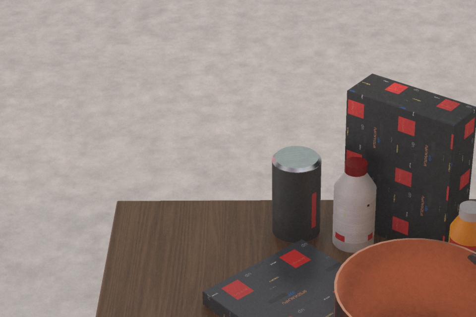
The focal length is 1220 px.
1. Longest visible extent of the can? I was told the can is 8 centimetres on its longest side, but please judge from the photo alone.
13 centimetres
